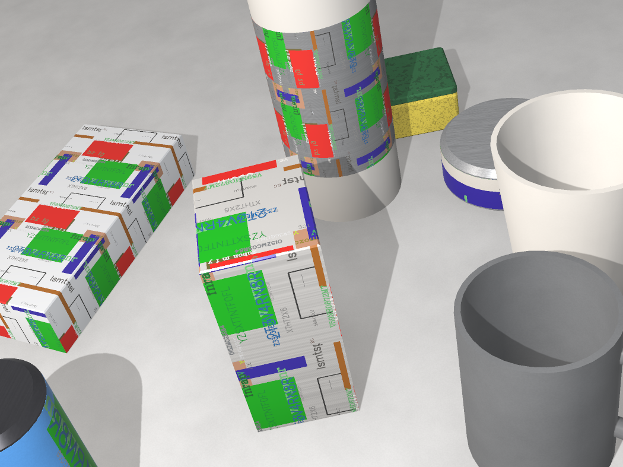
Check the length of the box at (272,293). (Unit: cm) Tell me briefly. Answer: Maybe 14.6 cm.
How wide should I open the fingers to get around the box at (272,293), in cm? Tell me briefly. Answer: Around 5.8 cm across.
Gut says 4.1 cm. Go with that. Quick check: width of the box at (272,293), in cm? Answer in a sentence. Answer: That'd be about 5.8 cm.
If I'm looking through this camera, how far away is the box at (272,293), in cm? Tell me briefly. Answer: Approximately 42.9 cm.
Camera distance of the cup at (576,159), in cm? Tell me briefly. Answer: Close to 50 cm.
